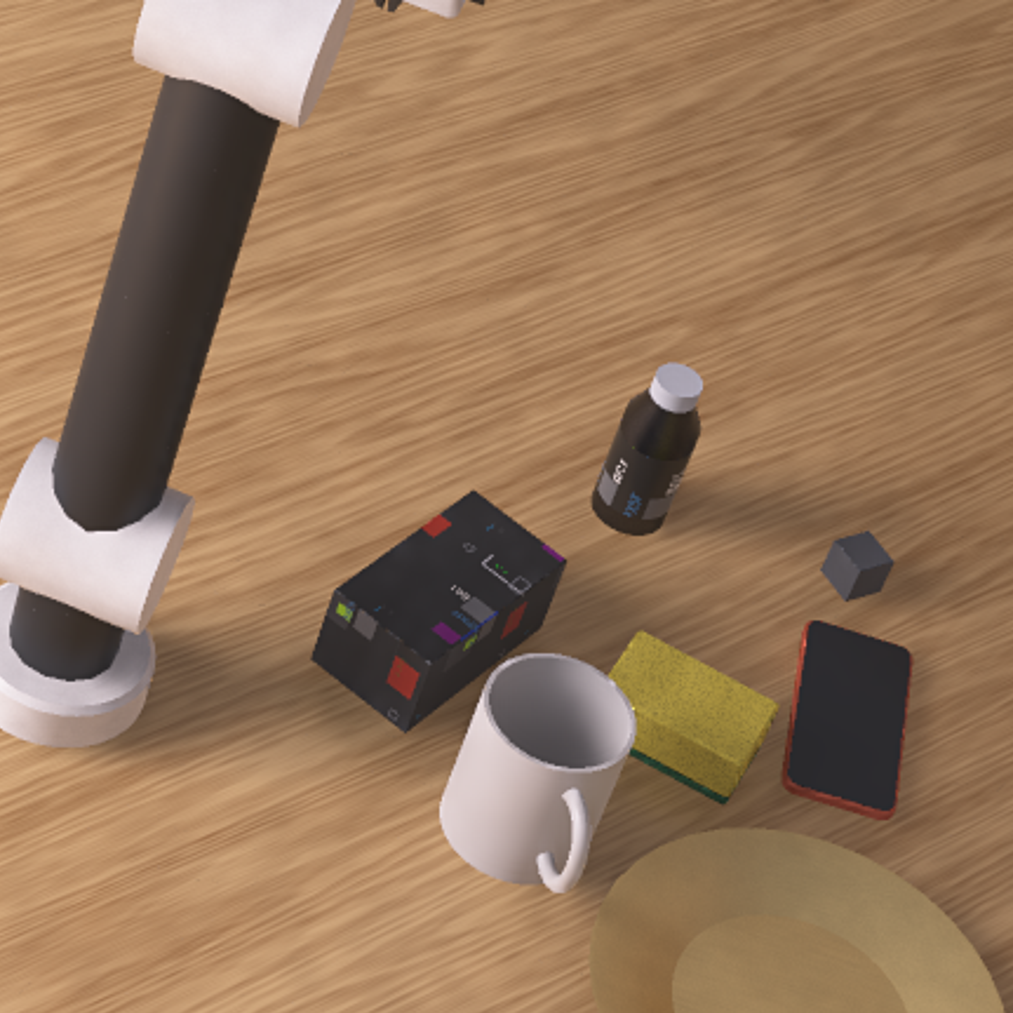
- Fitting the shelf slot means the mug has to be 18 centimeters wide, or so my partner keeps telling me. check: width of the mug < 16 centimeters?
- Yes.
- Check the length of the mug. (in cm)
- Approximately 13 centimeters.
